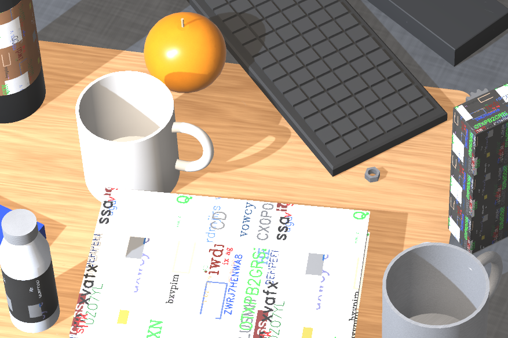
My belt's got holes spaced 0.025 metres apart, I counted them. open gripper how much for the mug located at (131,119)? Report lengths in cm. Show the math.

Distance: about 211.3 cm
Edges: (79, 141), (194, 125)
Apparent span = sqrt((194 - 79)^2 + (141 - 125)^2) = 116 px
Focal length: about 2320 px
Actual span = distance * apparent span / focal length = 211.3 * 116 / 2320 = 10.6 cm
